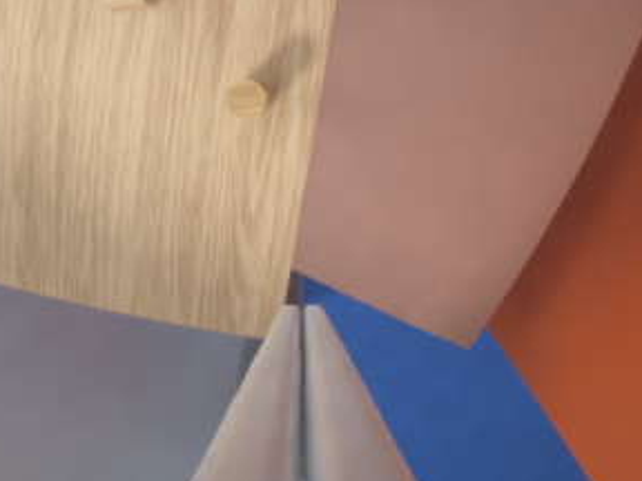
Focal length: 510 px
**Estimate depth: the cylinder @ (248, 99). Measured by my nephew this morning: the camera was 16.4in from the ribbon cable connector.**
about 13.2in

